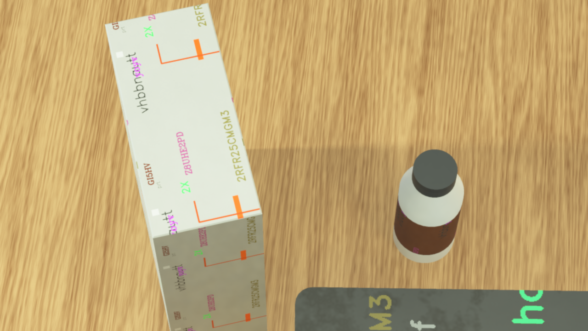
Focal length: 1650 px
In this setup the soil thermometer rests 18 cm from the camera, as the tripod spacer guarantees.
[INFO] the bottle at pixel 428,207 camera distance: 112.2 cm
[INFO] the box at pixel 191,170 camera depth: 99.7 cm
